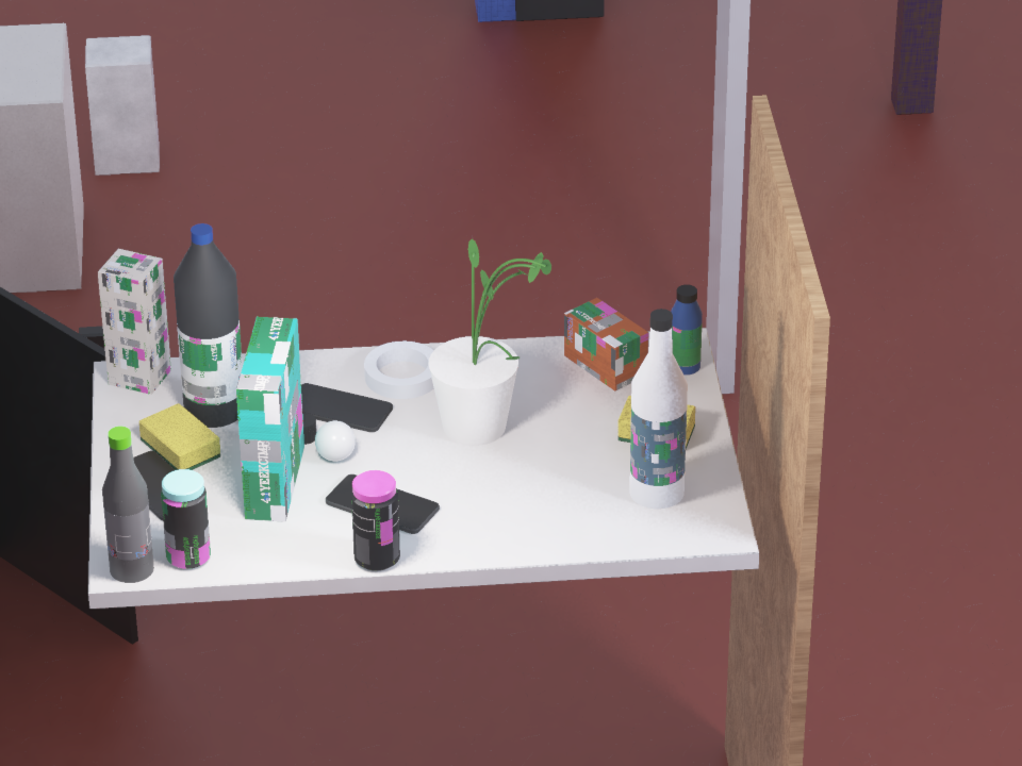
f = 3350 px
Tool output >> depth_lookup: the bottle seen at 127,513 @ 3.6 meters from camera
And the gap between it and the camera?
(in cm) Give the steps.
Depth ≈ 360.0 cm (from the question)
There's nothing to calculate: the depth is 360.0 cm.
